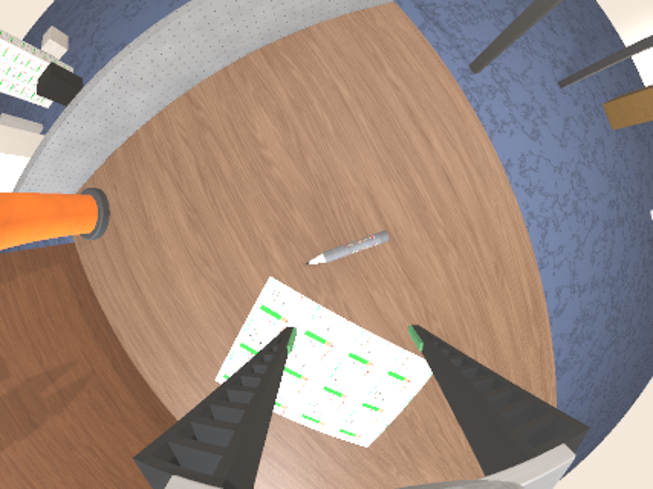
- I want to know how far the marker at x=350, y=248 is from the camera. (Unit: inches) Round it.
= 13
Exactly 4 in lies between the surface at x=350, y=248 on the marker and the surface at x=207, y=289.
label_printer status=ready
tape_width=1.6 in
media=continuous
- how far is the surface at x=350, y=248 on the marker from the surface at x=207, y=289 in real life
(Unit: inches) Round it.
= 4
